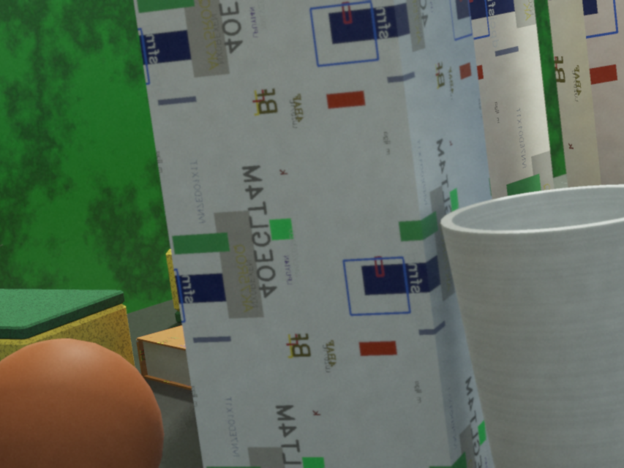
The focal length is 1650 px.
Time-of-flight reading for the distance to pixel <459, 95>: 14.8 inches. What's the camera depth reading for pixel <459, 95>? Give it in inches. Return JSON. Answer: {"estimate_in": 14.8}
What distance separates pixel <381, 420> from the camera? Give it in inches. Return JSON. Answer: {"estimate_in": 14.2}
